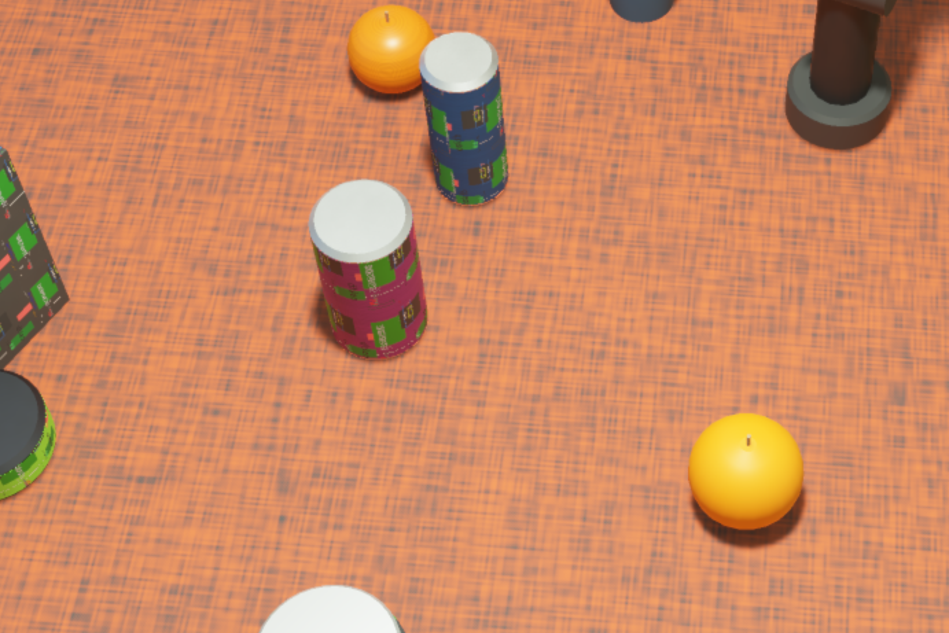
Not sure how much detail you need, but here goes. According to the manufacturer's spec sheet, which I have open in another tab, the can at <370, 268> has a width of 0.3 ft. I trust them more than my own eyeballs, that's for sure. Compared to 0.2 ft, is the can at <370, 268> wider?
Yes.
